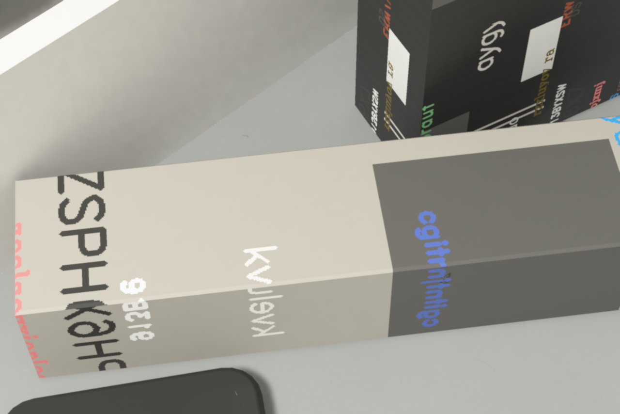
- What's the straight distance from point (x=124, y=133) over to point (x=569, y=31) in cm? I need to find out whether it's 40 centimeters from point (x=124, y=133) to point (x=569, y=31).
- 13.3 centimeters.
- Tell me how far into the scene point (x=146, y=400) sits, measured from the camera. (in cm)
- 35.1 centimeters.
